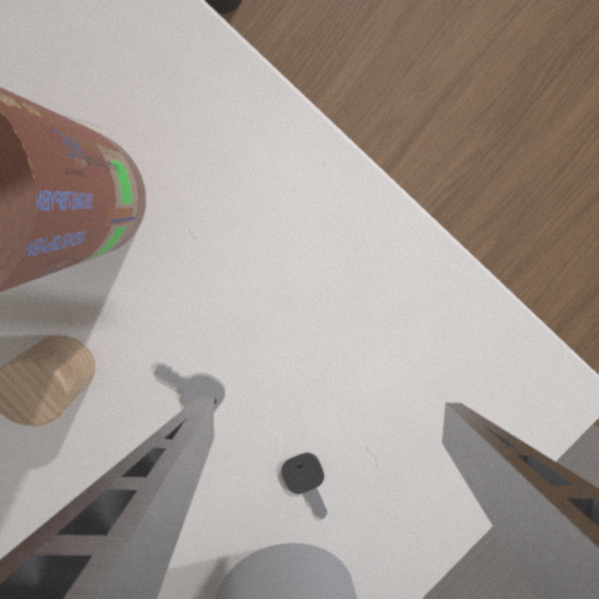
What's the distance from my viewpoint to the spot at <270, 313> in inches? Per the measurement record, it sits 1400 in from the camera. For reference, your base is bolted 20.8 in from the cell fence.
I think there's been a mix-up: it looks like 8.3 in, not 1400 in.
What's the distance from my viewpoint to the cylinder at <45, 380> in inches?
6.7 in
